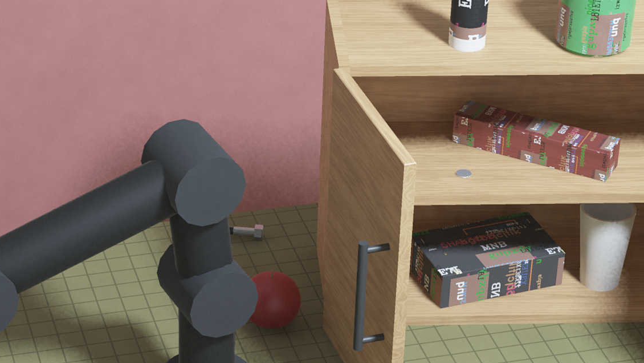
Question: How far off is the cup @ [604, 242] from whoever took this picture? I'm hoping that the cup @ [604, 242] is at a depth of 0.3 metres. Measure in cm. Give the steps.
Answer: Physical size ≈ 5.7 cm
Opposite edges: (580, 247), (627, 247)
Size in pixels = 627 - 580 = 47 px
Focal length ≈ 2110 px
Distance from the camera = focal length * physical size / size in pixels = 2110 * 5.7 / 47 = 255.9 cm
